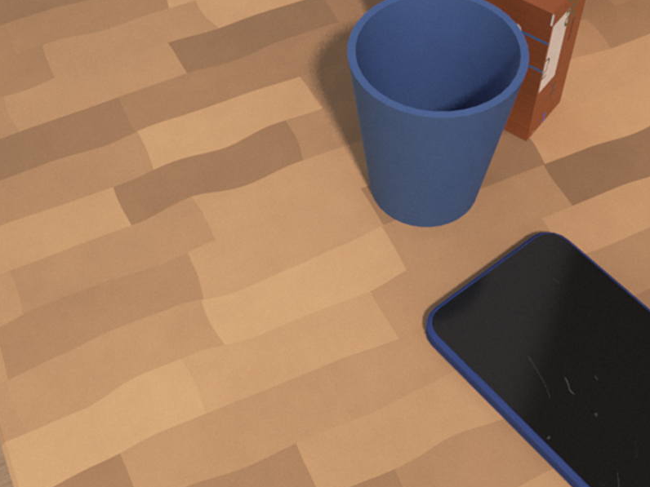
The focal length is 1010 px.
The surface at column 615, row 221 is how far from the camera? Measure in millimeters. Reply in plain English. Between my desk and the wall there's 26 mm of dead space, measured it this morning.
It's about 428 mm away.
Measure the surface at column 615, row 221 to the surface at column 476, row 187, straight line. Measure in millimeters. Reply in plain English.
Somewhere around 63 mm.
